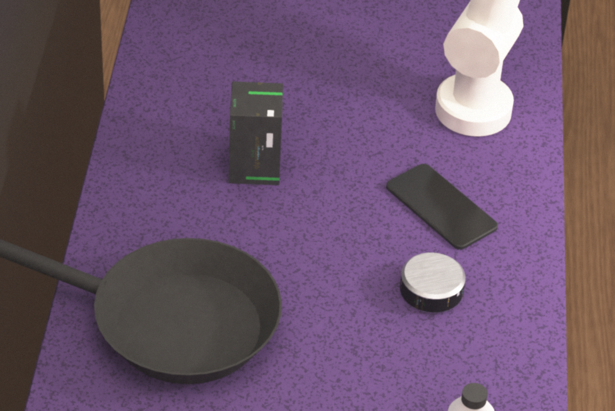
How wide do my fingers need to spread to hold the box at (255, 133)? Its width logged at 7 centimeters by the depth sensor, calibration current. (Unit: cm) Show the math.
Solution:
Actual size = 7.0 cm (from the question)
Answer: 7.0 cm
